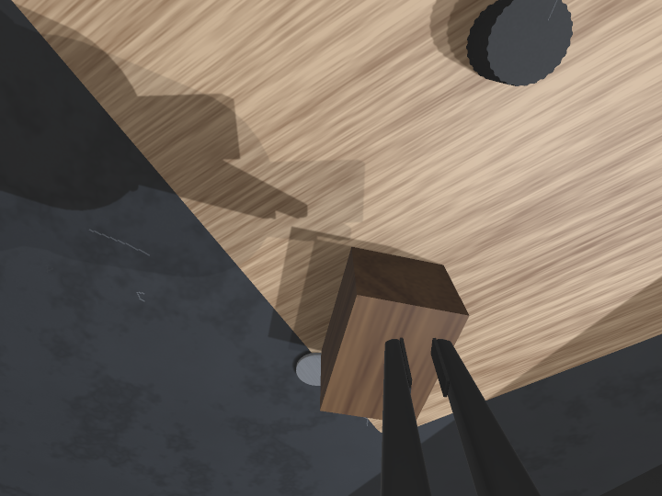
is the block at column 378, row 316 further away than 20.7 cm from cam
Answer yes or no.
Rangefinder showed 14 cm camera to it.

No

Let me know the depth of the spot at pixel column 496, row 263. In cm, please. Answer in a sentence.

The spot at pixel column 496, row 263 sits 17.1 cm from the camera.

